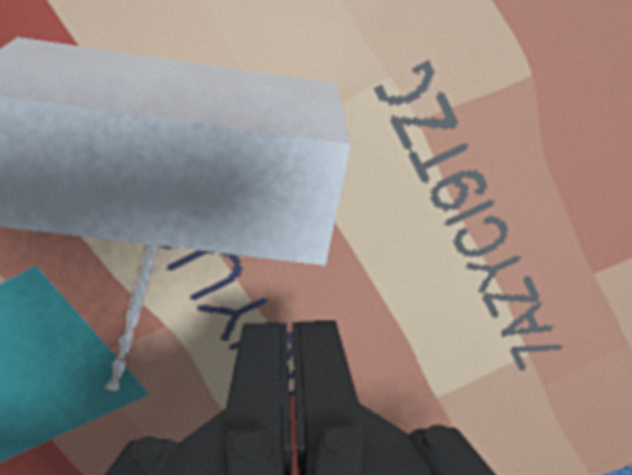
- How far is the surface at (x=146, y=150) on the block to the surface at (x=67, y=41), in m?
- Approx. 0.041 m
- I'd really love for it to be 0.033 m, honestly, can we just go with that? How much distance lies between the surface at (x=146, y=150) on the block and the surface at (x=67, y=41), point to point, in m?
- Approx. 0.041 m
